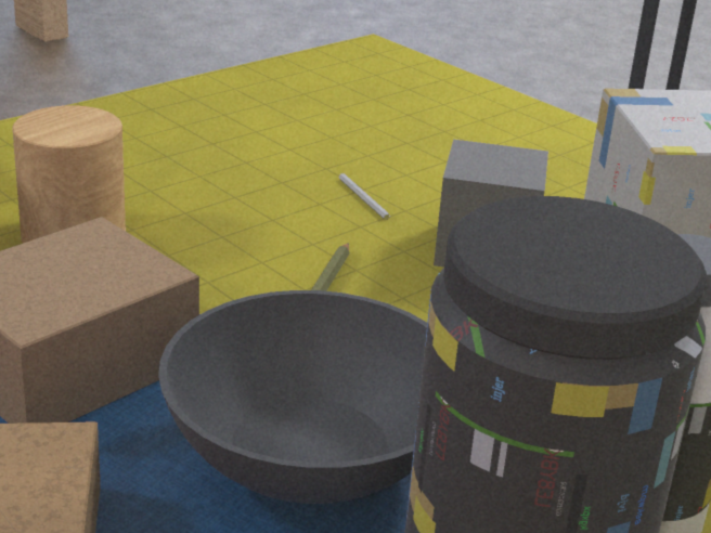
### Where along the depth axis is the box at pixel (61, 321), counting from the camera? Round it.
0.48 meters

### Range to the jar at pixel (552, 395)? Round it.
0.33 meters

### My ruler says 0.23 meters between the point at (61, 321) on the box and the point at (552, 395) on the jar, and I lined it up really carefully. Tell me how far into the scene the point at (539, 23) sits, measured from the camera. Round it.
3.02 meters

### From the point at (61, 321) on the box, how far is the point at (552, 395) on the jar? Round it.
0.23 meters

